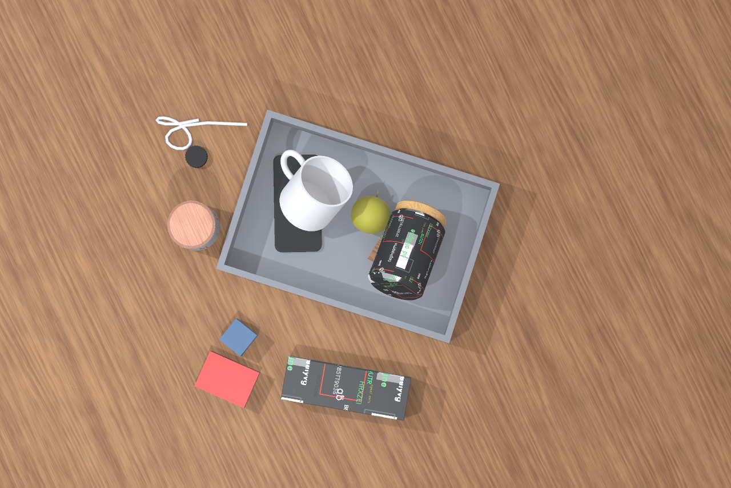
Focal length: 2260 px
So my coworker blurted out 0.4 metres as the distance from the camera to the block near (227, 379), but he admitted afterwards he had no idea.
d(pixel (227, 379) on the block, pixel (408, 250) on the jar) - 0.4 metres
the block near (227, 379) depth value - 3.5 metres
